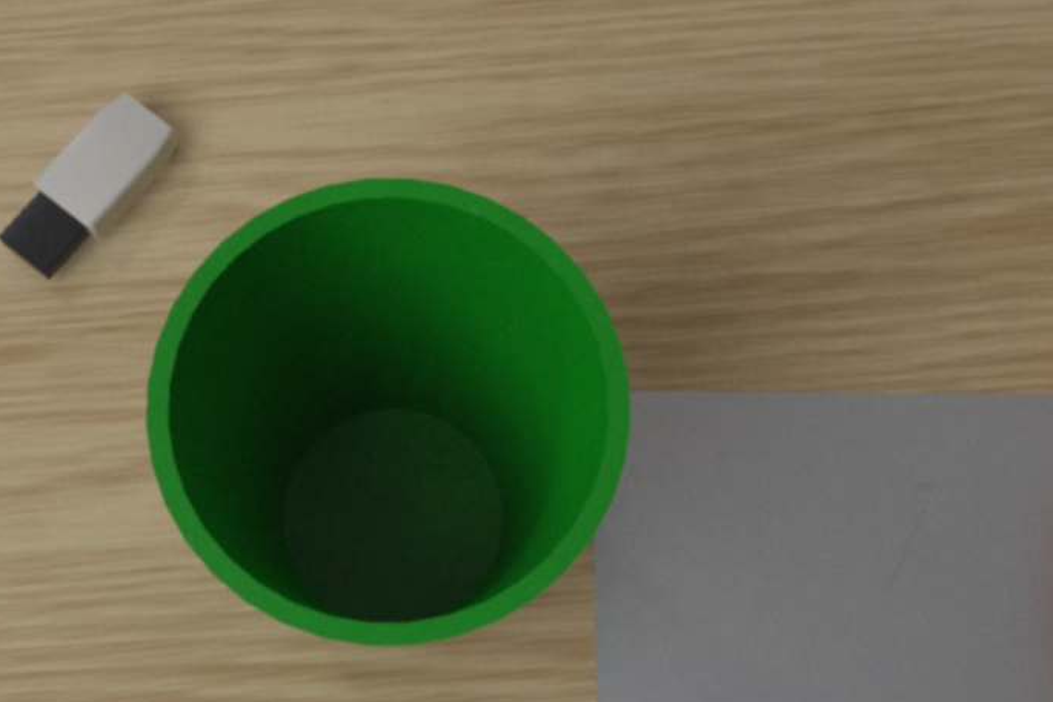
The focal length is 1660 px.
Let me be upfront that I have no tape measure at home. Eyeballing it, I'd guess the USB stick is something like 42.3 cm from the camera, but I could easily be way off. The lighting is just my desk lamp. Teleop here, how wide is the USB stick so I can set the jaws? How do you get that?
Distance from the camera ≈ 31.6 cm
Opposite edges: (56, 158), (120, 215)
Size in pixels = √((120 - 56)² + (215 - 158)²) = 86 px
Actual size = distance from the camera · size in pixels / focal length = 31.6 · 86 / 1660 = 1.6 cm
